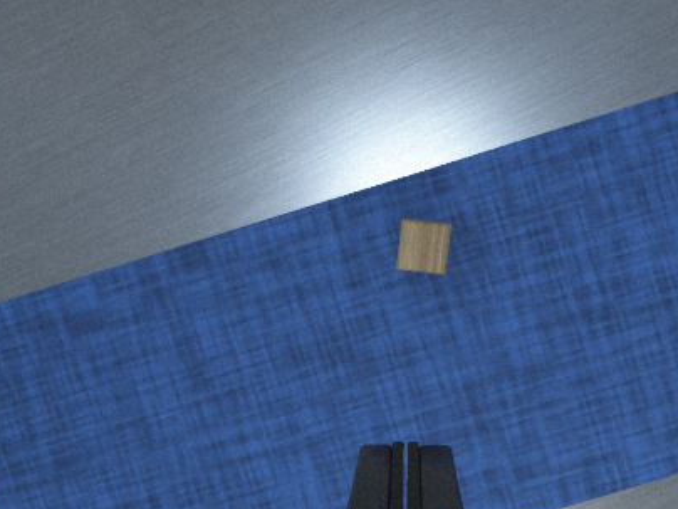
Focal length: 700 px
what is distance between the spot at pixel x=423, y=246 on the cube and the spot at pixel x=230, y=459 around 18.8 centimeters
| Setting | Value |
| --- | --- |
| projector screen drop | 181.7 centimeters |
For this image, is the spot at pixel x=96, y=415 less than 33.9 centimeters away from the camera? no
